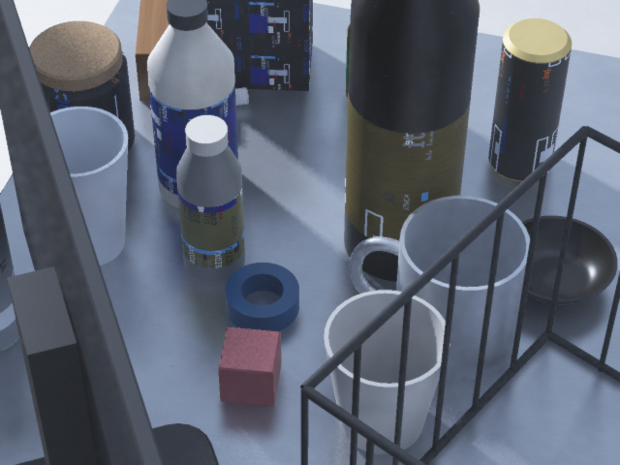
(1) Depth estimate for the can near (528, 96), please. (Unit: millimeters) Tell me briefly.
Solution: Relative to the camera, the can near (528, 96) sits at a depth of 1173 mm.
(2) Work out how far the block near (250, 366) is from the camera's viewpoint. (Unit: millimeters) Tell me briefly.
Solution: The z-distance from the camera to the block near (250, 366) is 1059 mm.
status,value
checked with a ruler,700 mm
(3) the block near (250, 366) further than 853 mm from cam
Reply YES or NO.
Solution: NO
